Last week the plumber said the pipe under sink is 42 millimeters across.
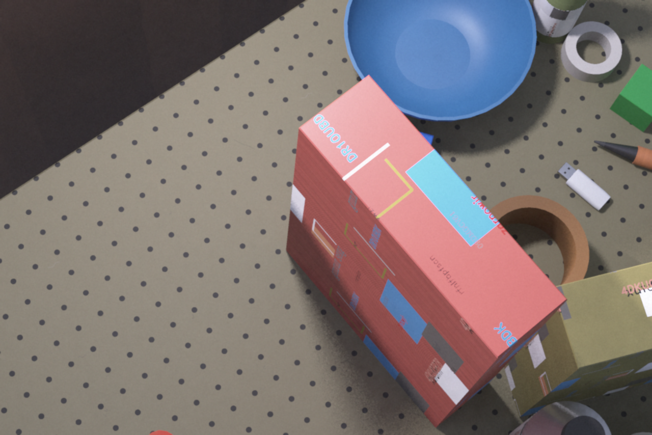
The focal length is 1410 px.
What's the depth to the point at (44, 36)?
1435 millimeters

